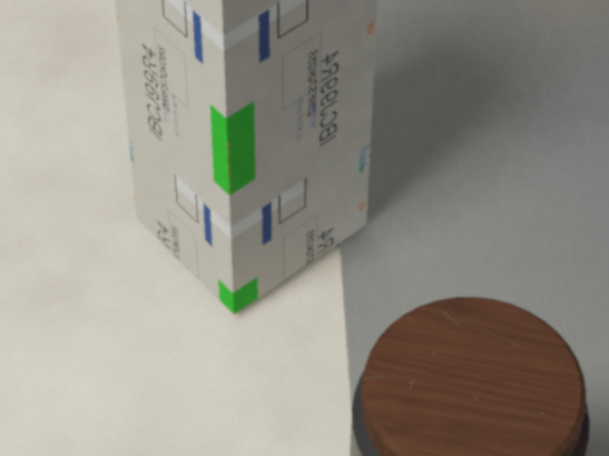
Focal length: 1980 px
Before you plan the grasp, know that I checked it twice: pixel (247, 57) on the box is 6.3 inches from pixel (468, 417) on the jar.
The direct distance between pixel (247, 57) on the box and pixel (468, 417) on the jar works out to 6.3 inches.
